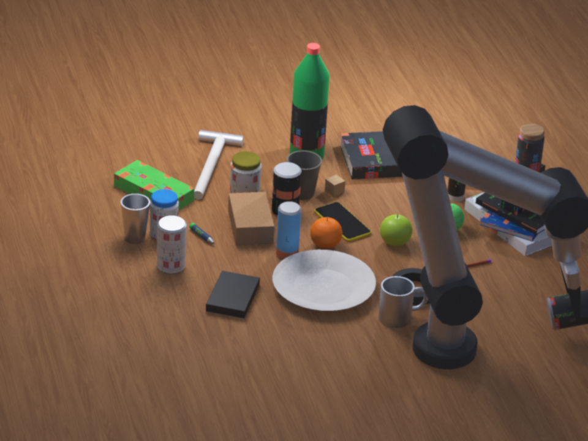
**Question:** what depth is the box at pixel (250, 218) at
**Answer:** 4.9 m

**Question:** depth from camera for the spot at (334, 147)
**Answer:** 5.3 m

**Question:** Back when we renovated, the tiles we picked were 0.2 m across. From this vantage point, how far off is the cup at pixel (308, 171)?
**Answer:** 5 m

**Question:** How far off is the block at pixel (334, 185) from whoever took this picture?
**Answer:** 5.1 m

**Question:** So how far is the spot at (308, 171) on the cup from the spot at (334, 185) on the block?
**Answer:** 0.1 m

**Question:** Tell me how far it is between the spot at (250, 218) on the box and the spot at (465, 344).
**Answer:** 0.6 m

